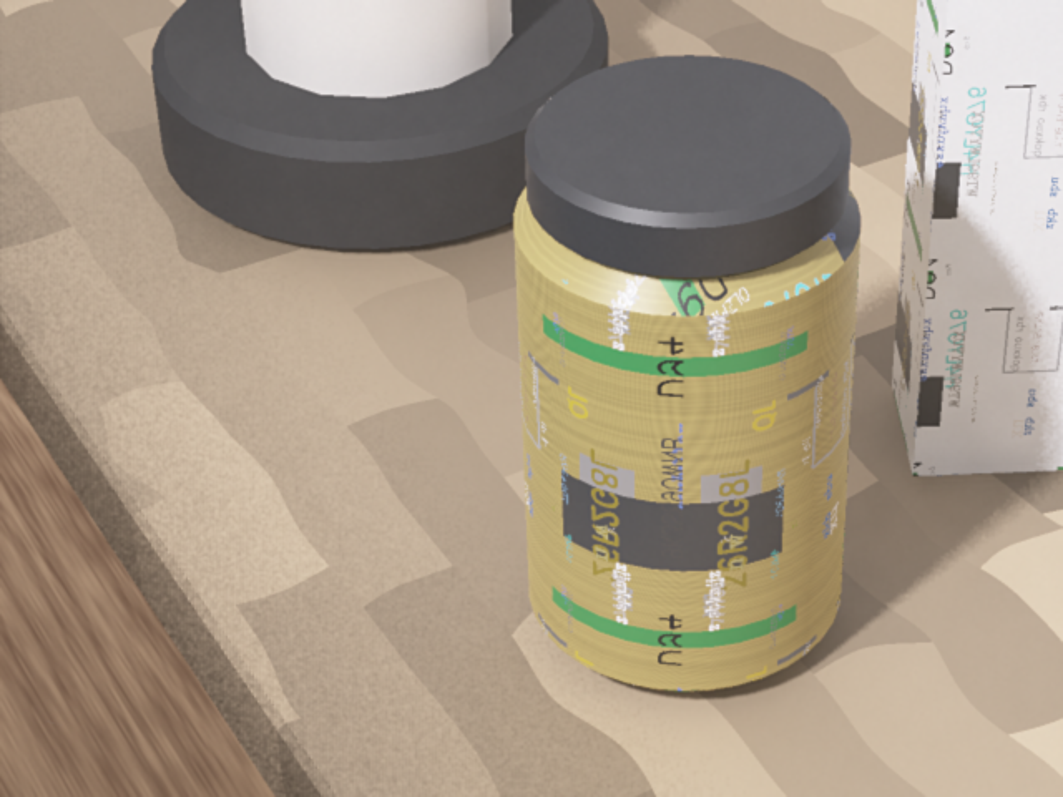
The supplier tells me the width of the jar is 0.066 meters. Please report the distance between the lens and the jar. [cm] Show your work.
Physical size ≈ 6.6 cm (given)
Edge pixels: (520, 373), (852, 373)
Size in the image = 852 - 520 = 332 px
Focal length ≈ 2560 px
Depth = focal length * physical size / size in the image = 2560 * 6.6 / 332 = 50.9 cm
